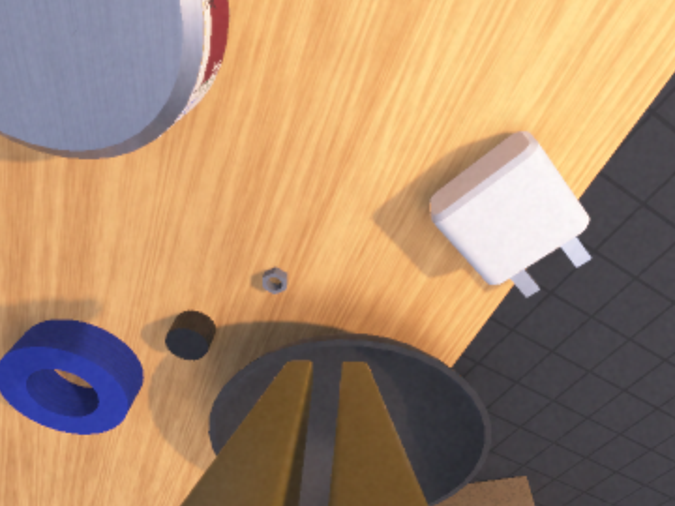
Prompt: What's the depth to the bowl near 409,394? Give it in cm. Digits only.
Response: 23.3

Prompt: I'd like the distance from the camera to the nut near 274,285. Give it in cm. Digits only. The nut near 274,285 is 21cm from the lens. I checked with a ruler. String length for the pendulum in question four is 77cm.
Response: 21

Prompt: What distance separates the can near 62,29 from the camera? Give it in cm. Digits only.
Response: 13.2

